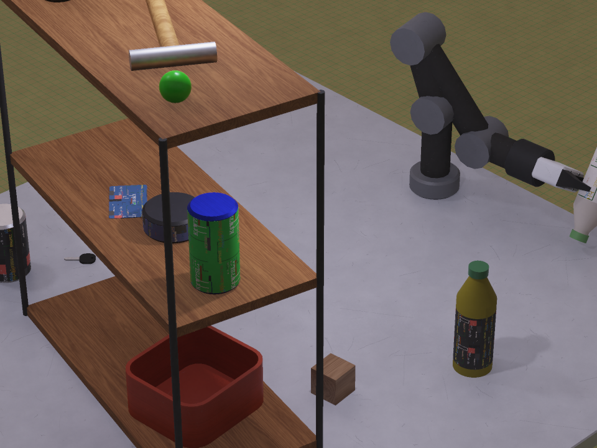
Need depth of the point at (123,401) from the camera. Roughly 2.55 m.
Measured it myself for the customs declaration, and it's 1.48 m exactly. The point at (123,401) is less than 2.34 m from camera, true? Yes.
